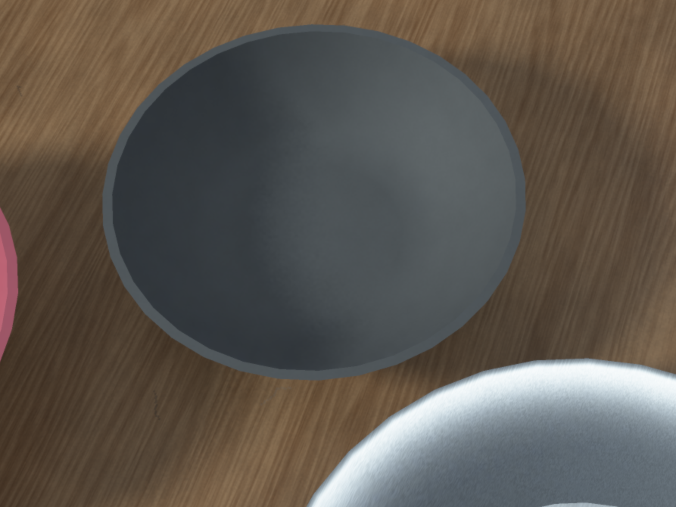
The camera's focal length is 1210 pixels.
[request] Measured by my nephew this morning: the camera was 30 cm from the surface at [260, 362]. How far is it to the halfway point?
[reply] 15 cm.
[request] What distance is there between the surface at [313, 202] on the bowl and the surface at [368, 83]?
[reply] About 3.8 cm.
